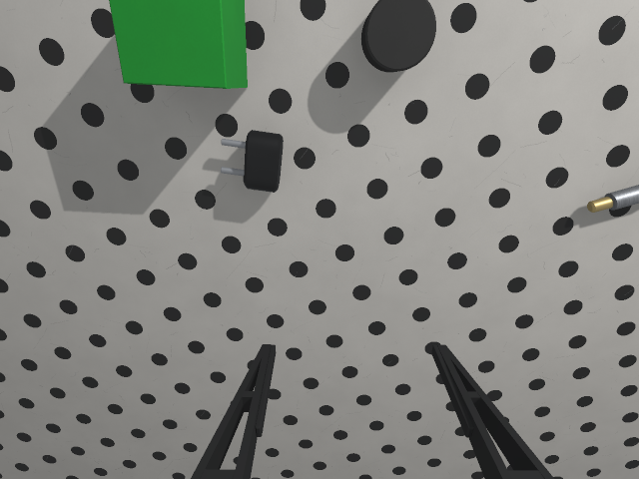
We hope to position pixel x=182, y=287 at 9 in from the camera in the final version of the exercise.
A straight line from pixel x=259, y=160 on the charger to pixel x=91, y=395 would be 12 in long.
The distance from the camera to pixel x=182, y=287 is 11 in.
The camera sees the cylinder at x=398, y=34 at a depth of 7 in.
